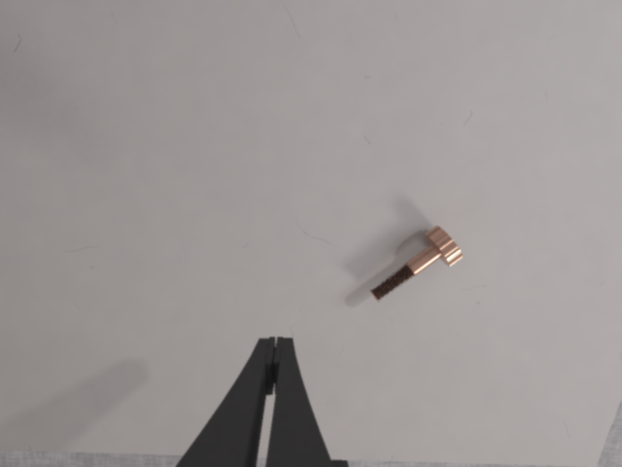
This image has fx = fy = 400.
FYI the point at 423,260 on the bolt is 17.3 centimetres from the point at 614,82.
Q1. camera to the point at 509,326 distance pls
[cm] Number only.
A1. 30.4

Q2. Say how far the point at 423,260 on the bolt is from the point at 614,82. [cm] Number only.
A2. 17.3

